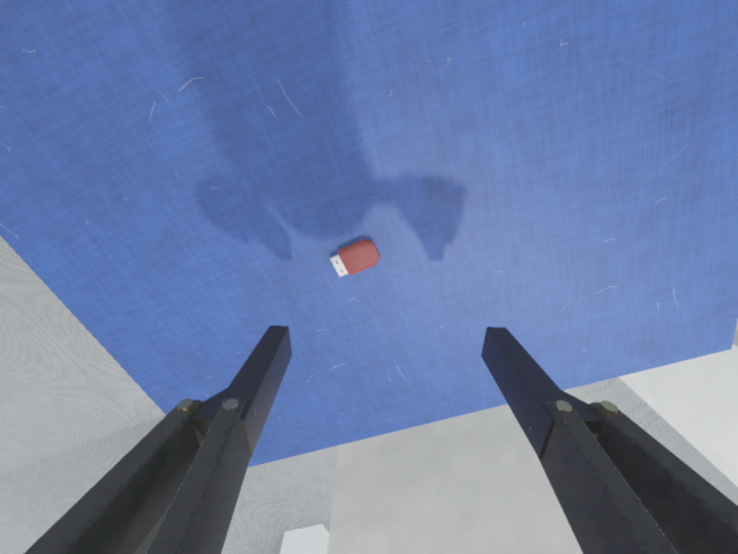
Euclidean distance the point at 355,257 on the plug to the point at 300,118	9.6 cm.
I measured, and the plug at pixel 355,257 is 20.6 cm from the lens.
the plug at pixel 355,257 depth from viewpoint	20.6 cm.
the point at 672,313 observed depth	23.6 cm.
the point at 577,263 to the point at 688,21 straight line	14.6 cm.
